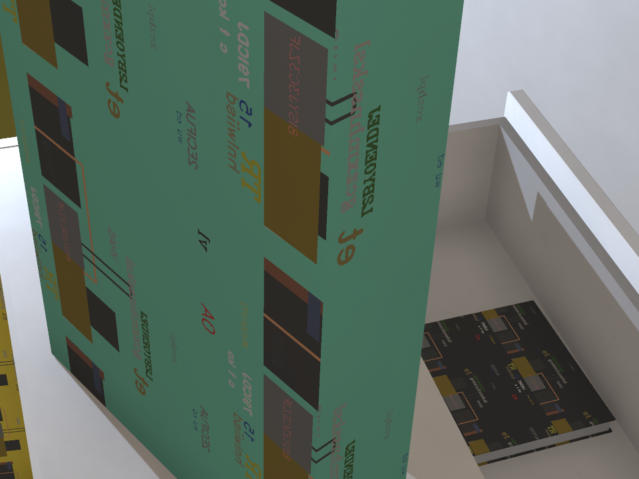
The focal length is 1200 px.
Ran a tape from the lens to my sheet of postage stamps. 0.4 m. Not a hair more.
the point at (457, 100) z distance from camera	1.26 m
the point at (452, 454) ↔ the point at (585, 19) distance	0.61 m
